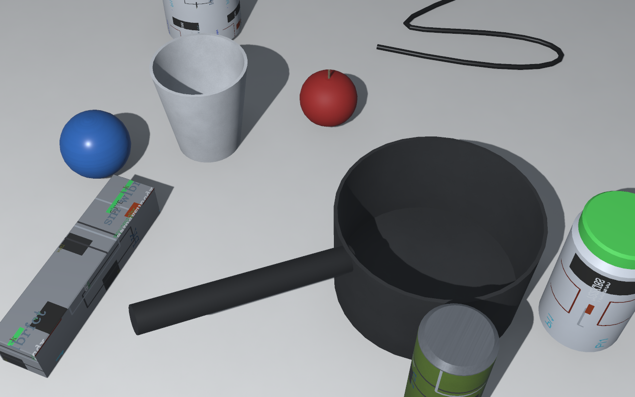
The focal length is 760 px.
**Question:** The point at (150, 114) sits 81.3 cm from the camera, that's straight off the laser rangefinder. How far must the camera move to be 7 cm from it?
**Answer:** 74.3 cm

